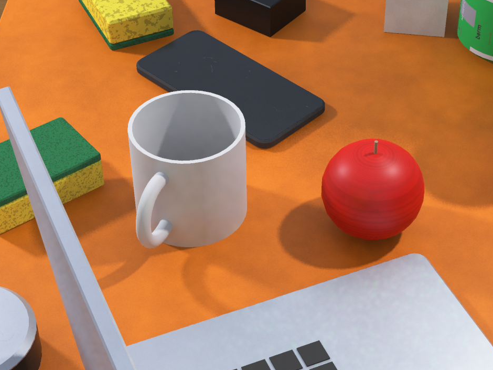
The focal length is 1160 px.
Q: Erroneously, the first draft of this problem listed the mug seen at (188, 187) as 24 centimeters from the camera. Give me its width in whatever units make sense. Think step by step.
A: Depth ≈ 80.2 cm
Endpoints: (131, 170), (245, 166)
Span in pixels = √((245 − 131)² + (170 − 166)²) = 114 px
Actual span = depth × span in pixels / focal length = 80.2 × 114 / 1160 = 7.9 cm
